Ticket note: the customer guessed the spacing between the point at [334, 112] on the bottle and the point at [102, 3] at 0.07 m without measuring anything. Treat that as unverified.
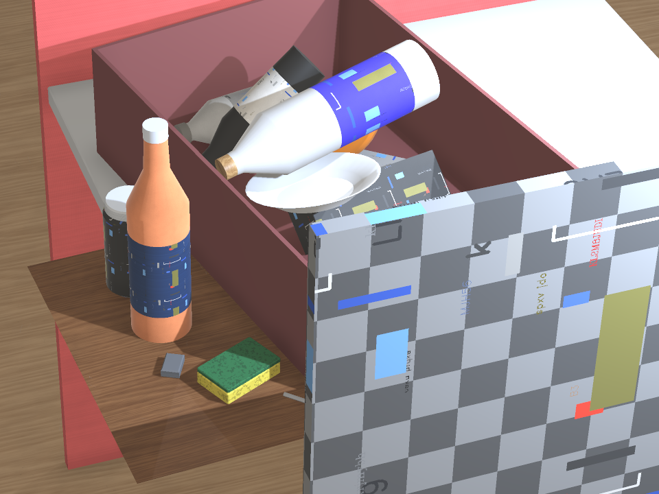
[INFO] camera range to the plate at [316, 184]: 2.71 m
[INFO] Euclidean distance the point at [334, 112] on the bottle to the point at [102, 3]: 0.5 m
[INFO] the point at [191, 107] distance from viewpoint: 2.97 m
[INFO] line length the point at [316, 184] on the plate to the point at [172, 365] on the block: 0.32 m
